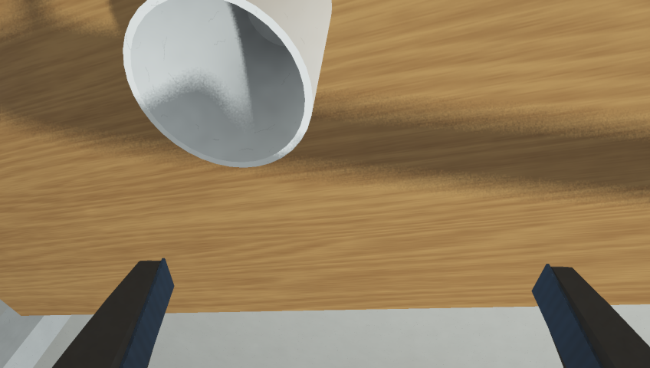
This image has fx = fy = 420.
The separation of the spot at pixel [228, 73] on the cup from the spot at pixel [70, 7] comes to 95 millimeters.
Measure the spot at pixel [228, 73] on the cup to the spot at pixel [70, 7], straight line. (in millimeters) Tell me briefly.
It comes to 95 millimeters.

